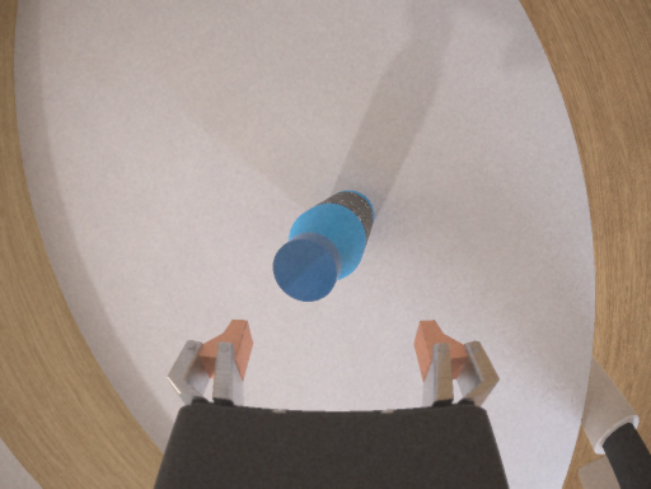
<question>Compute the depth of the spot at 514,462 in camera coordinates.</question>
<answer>309 mm</answer>
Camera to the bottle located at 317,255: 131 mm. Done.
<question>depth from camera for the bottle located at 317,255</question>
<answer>131 mm</answer>
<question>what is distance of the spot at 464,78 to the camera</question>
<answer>213 mm</answer>
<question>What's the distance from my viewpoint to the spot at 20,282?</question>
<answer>341 mm</answer>
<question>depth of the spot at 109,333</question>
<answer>406 mm</answer>
